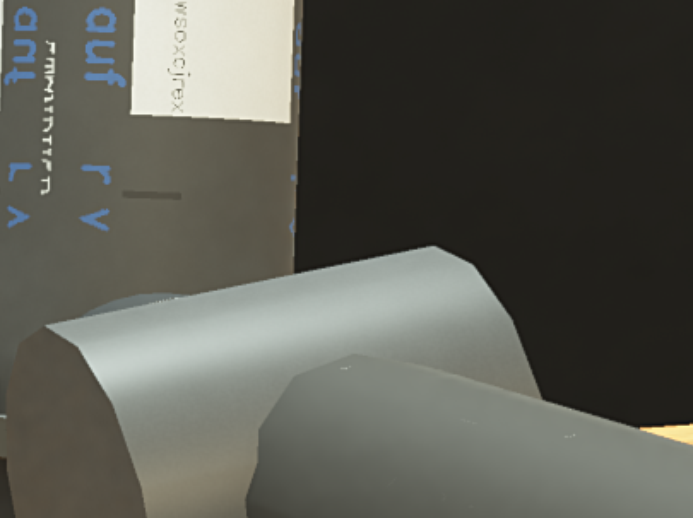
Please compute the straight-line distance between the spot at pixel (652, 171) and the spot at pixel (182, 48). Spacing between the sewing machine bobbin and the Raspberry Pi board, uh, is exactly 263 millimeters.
877 millimeters
